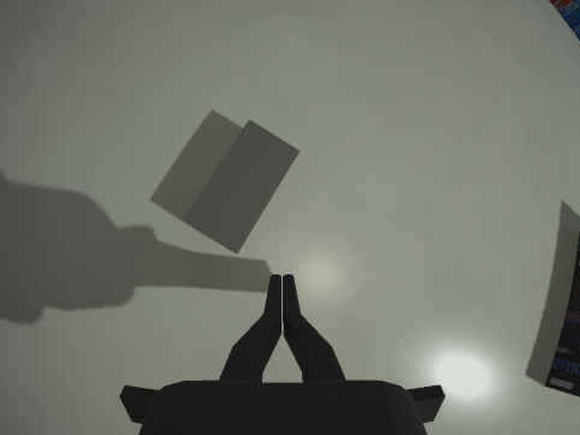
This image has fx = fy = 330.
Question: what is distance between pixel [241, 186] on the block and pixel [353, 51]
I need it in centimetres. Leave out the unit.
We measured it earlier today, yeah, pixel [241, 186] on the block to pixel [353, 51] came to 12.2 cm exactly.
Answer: 12.2

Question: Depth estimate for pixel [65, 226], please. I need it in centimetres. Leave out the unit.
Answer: 14.6

